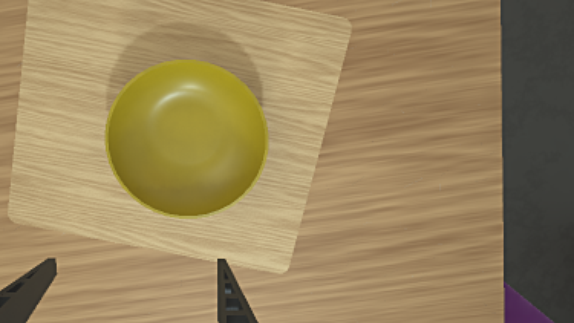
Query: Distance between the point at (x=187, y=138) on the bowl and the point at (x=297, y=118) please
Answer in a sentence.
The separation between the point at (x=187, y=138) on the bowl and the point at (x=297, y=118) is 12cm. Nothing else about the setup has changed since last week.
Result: It's 12cm.
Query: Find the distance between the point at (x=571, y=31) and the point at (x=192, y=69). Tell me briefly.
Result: 152cm
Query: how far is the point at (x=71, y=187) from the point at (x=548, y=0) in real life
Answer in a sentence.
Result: It comes to 157.1cm.
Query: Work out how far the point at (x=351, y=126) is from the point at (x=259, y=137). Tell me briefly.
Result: 10.5cm
